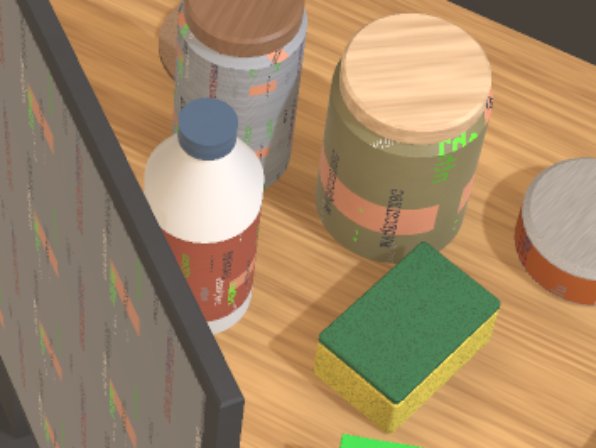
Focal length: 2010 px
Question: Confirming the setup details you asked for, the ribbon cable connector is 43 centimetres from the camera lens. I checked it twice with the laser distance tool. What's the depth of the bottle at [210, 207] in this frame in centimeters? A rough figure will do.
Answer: 102 centimetres.

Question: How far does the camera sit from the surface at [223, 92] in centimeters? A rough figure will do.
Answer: 109 centimetres.

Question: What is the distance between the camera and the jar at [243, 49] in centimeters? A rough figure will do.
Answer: 106 centimetres.

